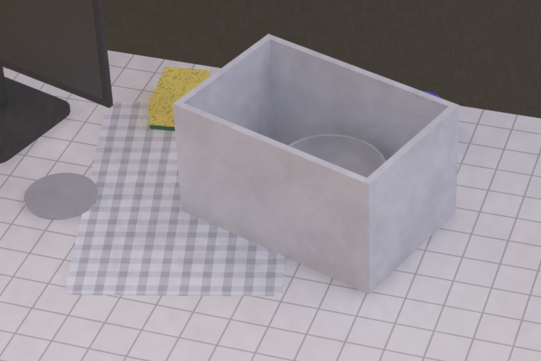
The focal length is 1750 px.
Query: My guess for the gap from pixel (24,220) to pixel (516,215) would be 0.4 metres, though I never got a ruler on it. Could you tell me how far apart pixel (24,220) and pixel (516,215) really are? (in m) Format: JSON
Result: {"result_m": 0.6}
